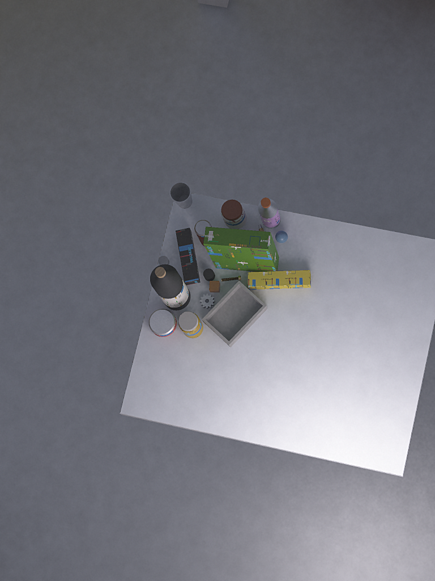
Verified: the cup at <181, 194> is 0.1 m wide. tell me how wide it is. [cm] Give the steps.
Real size ≈ 10.0 cm (as stated)
There's nothing to calculate: the width is 10.0 cm.
